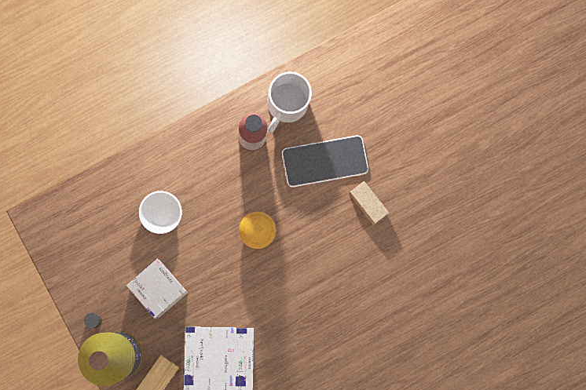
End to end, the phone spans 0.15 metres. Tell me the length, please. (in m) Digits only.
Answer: 0.15
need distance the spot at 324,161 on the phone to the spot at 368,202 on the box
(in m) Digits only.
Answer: 0.11
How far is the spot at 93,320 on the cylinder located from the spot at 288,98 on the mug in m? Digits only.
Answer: 0.54
